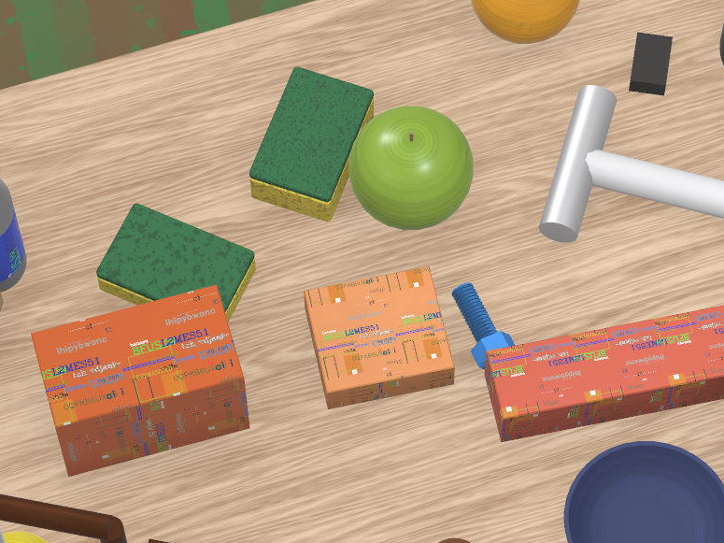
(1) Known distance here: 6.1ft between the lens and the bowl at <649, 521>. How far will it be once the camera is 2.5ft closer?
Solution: 3.6ft
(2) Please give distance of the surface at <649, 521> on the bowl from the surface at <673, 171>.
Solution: roughly 0.8ft
